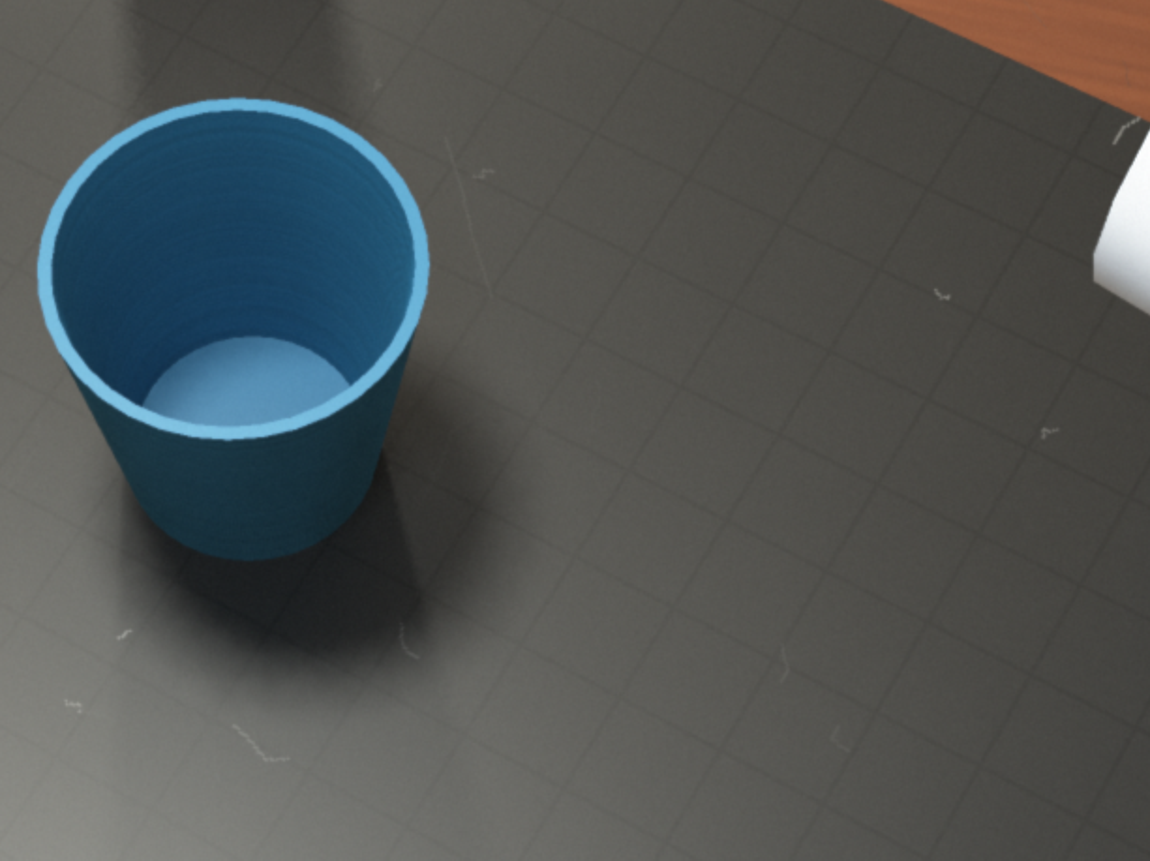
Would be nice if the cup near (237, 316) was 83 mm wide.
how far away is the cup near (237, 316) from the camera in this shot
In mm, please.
1013

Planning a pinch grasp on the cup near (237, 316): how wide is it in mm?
84

